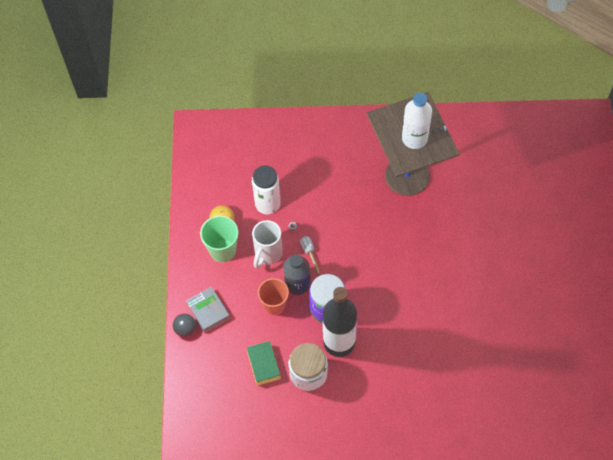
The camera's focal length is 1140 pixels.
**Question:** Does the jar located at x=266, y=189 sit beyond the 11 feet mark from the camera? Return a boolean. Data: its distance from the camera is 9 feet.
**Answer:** False

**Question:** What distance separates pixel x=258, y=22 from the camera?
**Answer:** 13 feet from the camera.

